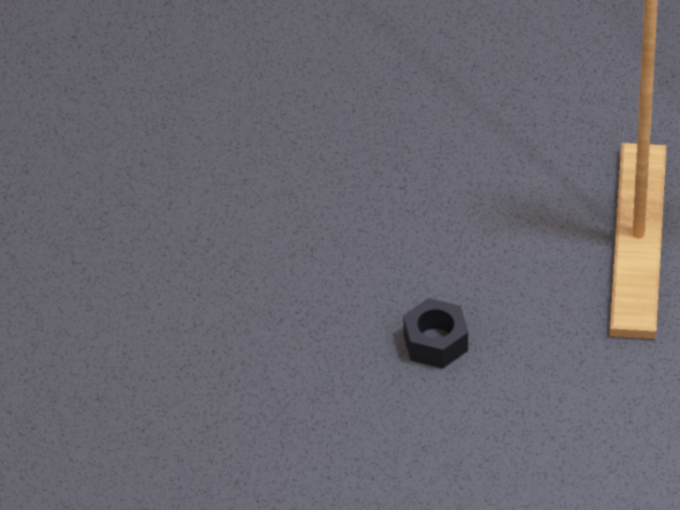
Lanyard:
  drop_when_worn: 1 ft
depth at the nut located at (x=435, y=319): 14 ft
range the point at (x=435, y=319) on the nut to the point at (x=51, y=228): 1 ft
